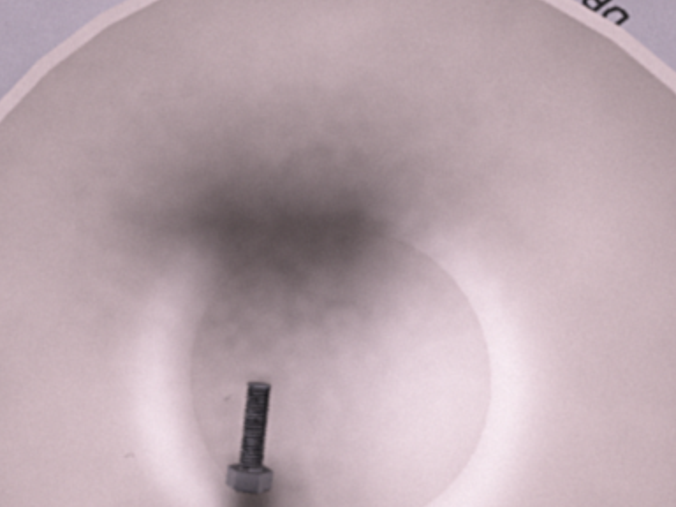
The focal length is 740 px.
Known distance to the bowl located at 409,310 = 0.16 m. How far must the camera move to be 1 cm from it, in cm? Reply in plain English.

That would be 15 cm.

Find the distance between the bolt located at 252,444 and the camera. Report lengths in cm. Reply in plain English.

Along the camera's viewing axis, the bolt located at 252,444 is 15.2 cm out.

